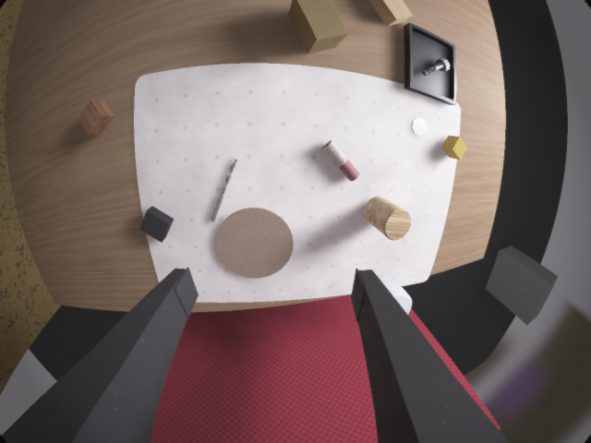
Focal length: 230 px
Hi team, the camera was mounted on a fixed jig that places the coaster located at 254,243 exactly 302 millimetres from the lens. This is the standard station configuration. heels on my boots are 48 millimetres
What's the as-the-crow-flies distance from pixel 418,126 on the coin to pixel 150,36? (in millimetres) As the crow flies, pixel 418,126 on the coin to pixel 150,36 is 397 millimetres.
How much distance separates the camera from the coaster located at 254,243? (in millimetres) In camera coordinates, the coaster located at 254,243 has a depth of 302 millimetres.
